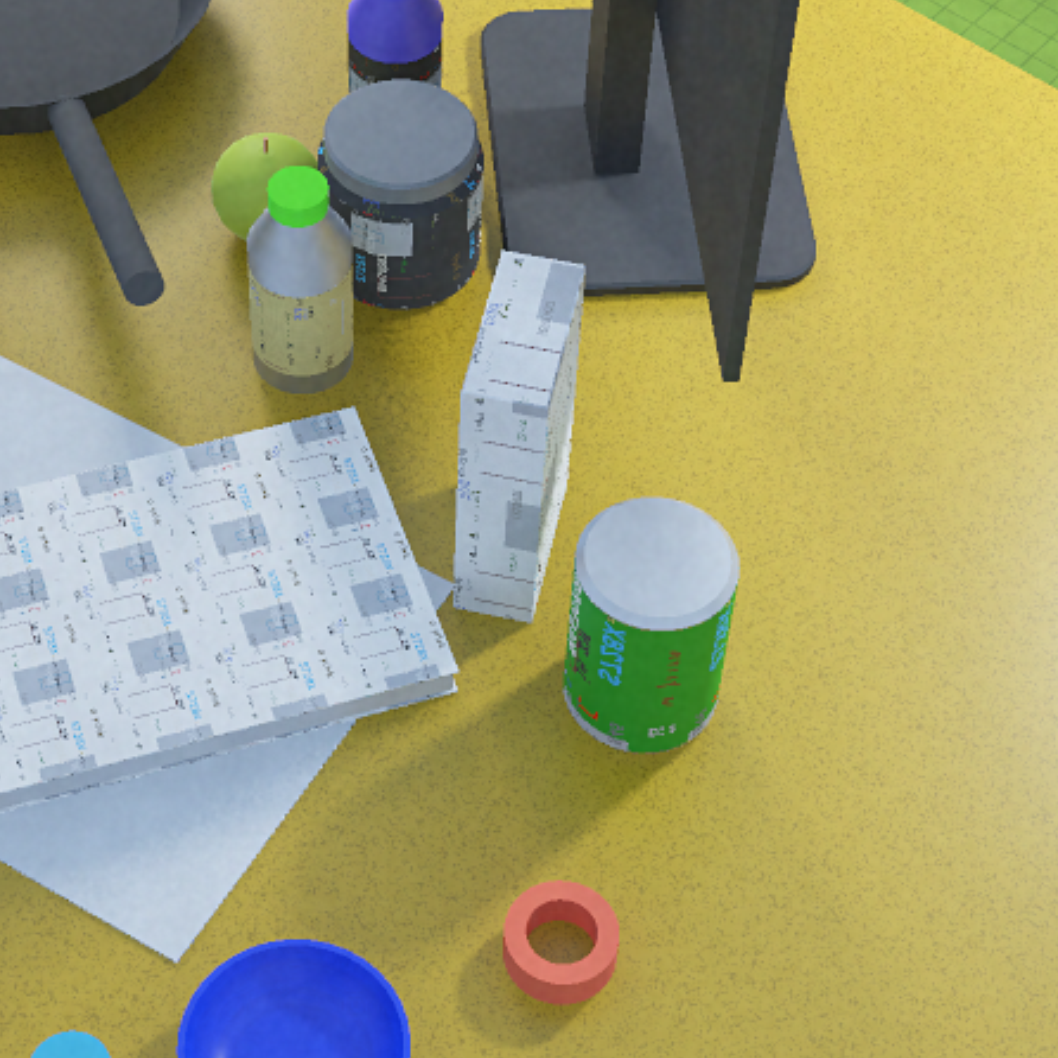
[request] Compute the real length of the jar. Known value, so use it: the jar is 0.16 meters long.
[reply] 0.16 meters.
